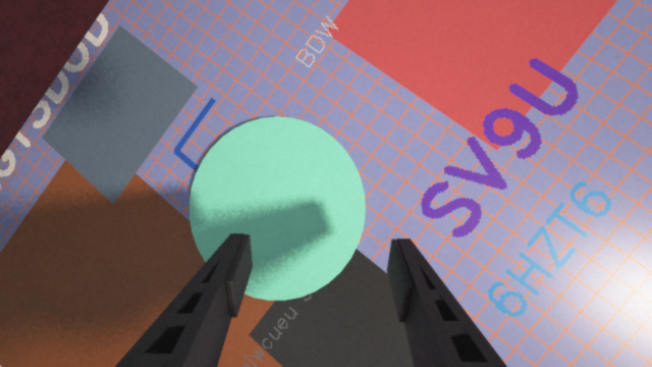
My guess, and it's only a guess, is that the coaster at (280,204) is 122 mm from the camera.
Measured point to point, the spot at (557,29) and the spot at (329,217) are 135 mm apart.
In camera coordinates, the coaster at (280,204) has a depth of 155 mm.
